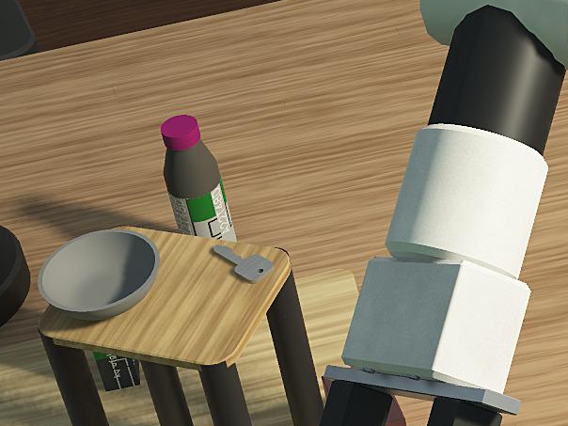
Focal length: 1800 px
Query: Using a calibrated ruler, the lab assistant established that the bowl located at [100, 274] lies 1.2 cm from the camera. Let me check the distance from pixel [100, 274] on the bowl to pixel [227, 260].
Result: Looks like 0.084m.
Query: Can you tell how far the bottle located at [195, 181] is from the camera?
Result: The depth is 1.44m.
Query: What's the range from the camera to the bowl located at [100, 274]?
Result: That 1.2 cm doesn't fit this picture. I'd estimate 1.176m.
